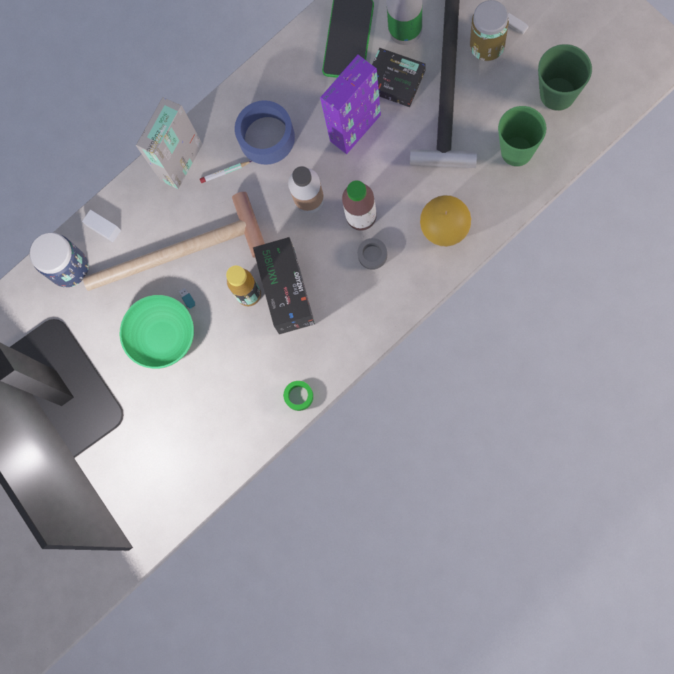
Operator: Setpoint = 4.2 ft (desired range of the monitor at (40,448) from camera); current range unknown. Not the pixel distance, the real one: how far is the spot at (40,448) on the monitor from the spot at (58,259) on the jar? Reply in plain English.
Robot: About 1.2 ft apart.
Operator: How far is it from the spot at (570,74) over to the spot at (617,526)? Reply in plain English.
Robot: It comes to 3.8 ft.
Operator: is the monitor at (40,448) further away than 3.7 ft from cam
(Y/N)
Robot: Y
